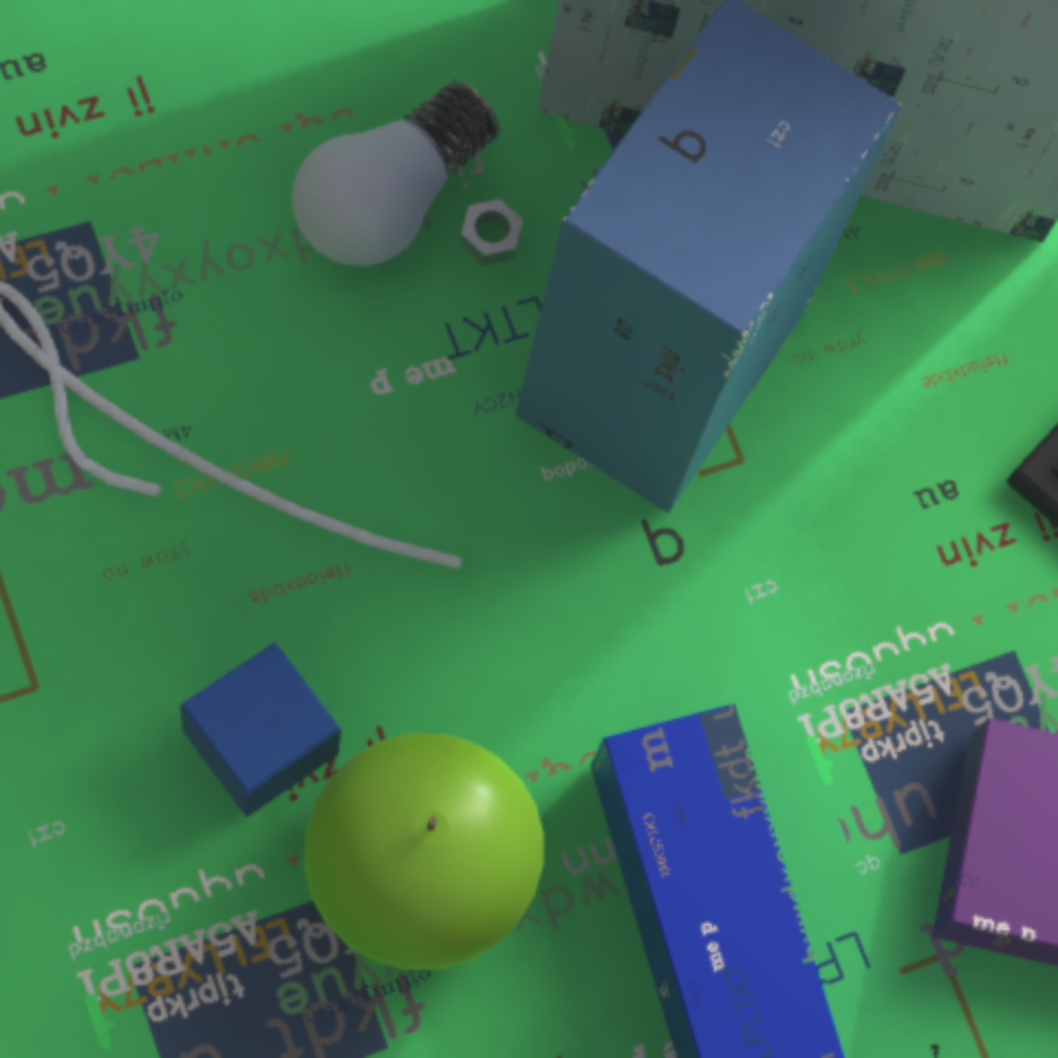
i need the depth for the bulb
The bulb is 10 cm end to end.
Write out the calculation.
True size ≈ 10.0 cm (from the question)
Endpoints: (300, 229), (499, 129)
Apparent size = √((499 - 300)² + (229 - 129)²) = 223 px
Focal length ≈ 2810 px
Distance from the camera = focal length · true size / apparent size = 2810 · 10.0 / 223 = 126.0 cm
